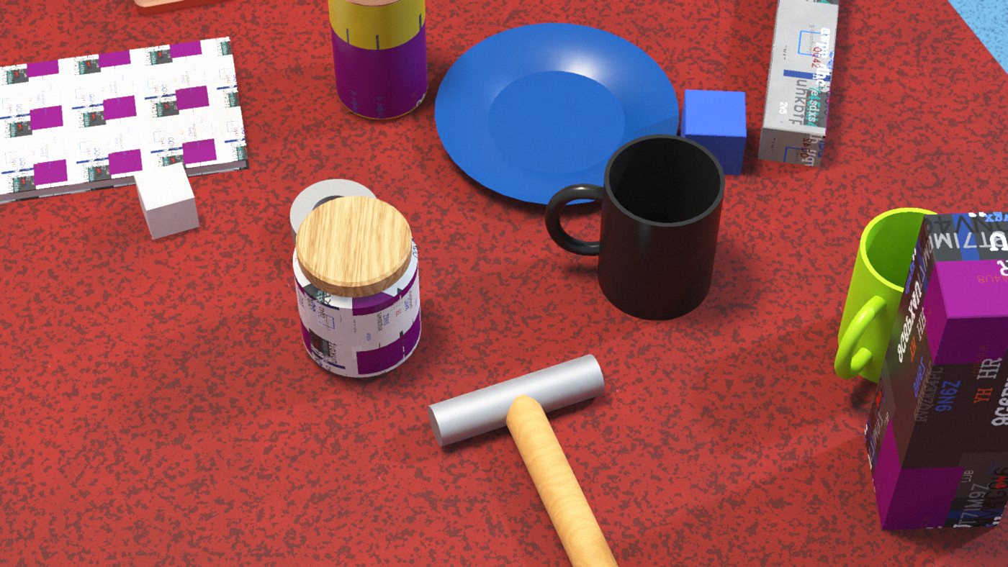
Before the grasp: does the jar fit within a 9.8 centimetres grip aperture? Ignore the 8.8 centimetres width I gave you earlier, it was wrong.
Yep.
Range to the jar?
Approximately 120.5 centimetres.
